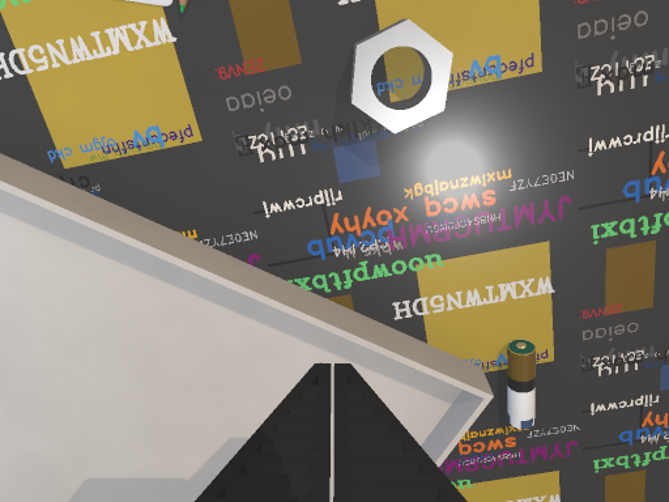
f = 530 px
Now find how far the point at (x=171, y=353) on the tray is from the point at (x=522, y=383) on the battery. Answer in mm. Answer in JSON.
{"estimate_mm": 188}
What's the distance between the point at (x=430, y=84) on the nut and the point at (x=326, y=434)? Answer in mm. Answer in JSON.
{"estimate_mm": 156}
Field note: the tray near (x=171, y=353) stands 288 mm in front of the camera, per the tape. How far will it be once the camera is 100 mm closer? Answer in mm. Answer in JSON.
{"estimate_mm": 188}
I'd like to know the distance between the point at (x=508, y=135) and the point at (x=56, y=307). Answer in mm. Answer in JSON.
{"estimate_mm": 241}
